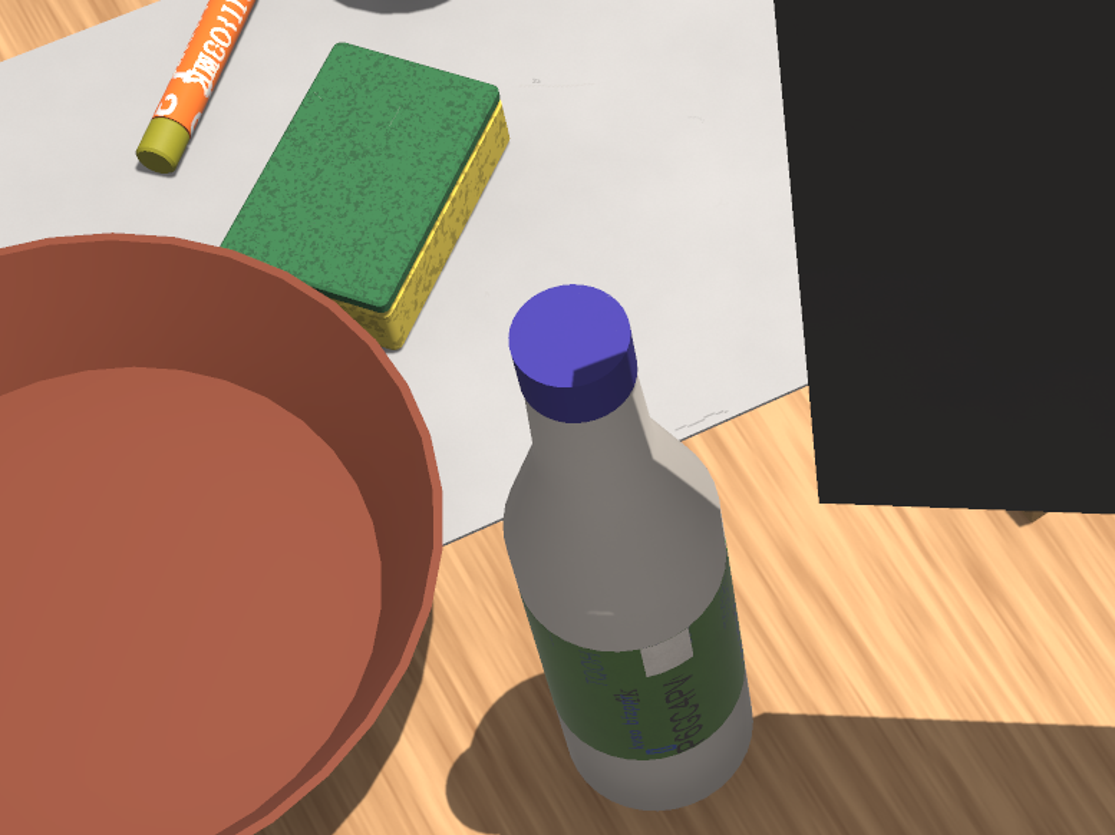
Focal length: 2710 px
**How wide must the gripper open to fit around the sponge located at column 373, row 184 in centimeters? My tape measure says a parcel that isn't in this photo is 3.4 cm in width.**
6.9

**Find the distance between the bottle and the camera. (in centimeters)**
72.2

